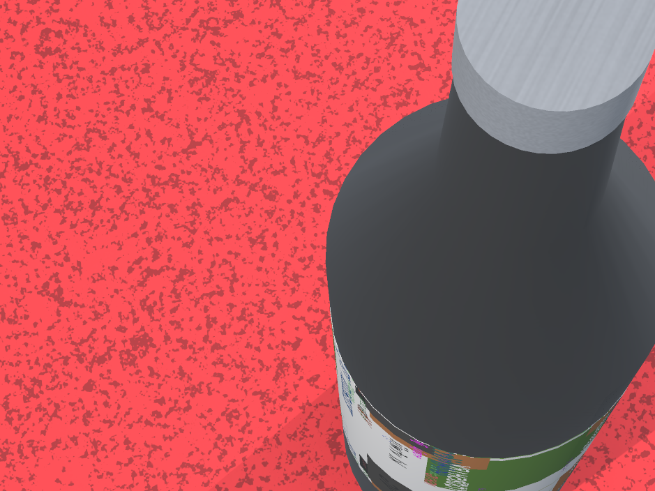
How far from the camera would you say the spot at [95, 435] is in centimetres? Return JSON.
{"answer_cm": 52.6}
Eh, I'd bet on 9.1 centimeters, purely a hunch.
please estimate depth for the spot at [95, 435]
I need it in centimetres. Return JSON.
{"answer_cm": 52.6}
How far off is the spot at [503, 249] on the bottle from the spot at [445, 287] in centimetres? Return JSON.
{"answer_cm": 1.9}
